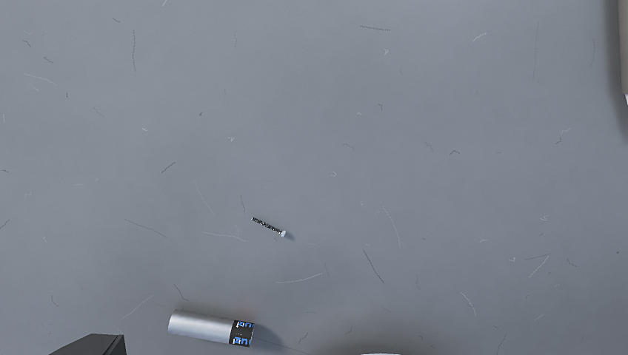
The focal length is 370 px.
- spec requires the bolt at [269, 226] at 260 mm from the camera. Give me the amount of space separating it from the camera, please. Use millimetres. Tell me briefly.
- It's 269 mm away.
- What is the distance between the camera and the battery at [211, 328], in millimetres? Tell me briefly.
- That's 291 mm.
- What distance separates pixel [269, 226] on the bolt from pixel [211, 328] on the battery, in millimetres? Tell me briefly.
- ~98 mm
